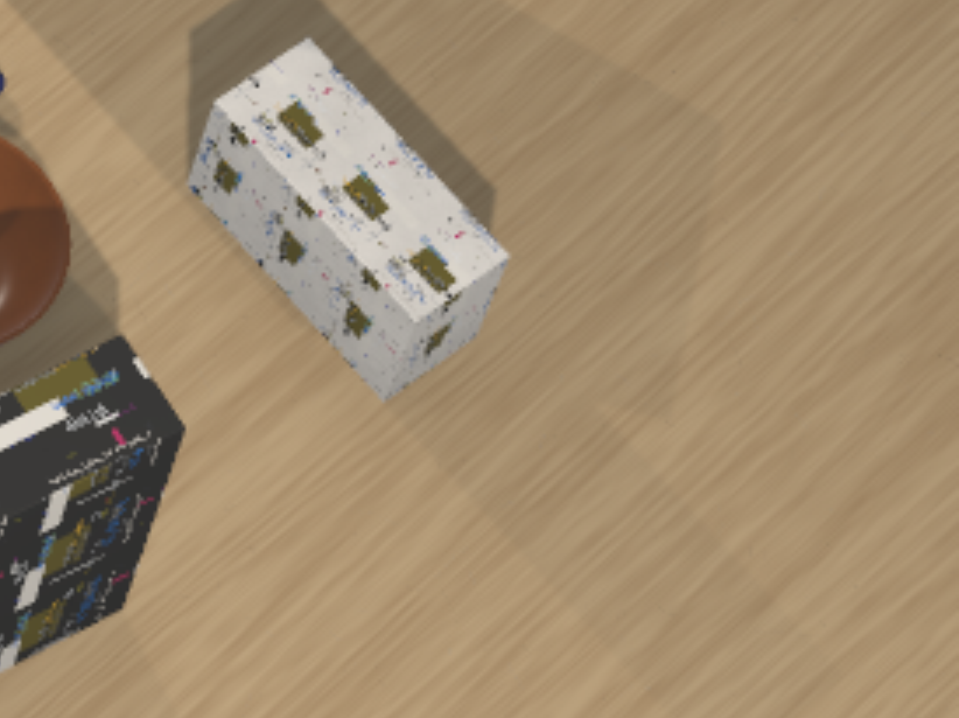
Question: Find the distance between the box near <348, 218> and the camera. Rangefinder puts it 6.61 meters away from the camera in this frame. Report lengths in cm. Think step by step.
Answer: Distance ≈ 661.0 cm, as given
No estimate is needed, so the answer is 661.0 cm.
